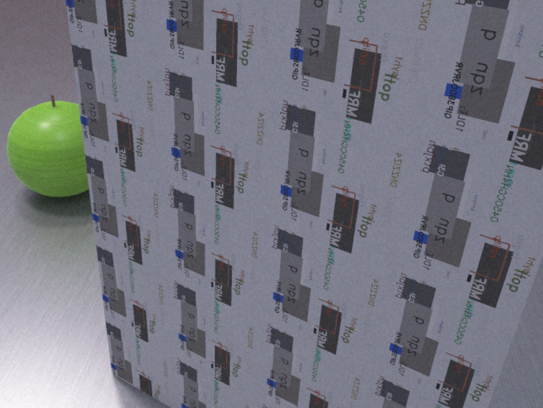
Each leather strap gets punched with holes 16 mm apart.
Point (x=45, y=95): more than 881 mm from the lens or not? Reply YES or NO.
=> NO
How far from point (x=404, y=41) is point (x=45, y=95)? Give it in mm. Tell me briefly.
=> About 601 mm, straight-line.
